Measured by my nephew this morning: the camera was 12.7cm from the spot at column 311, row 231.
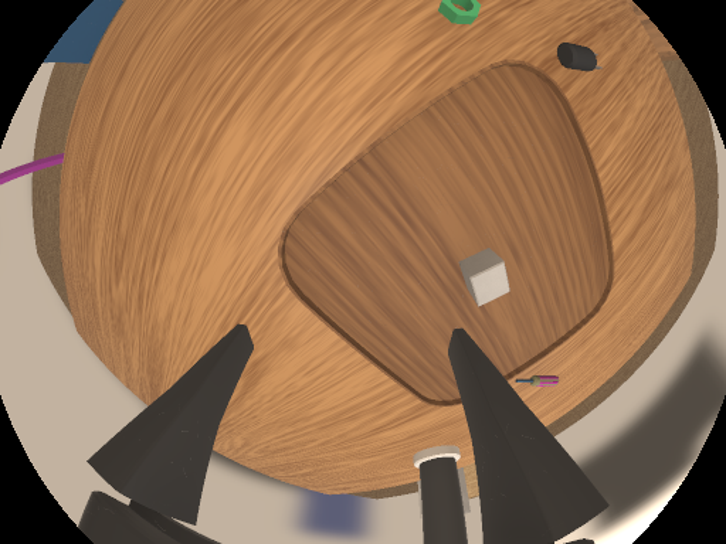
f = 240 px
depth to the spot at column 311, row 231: 12.7cm
